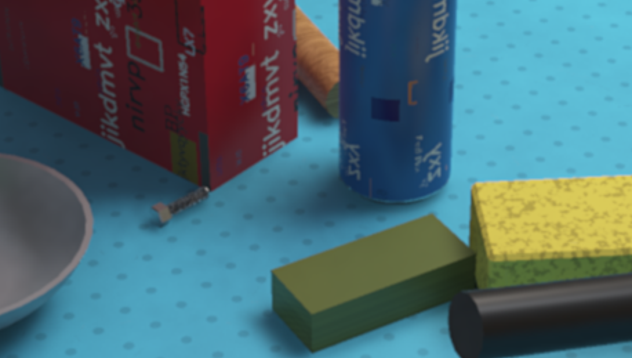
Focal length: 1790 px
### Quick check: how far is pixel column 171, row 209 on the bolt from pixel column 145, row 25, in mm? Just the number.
85

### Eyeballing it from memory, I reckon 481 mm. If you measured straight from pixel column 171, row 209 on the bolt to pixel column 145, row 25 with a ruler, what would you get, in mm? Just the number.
85

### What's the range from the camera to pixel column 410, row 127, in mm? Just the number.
807

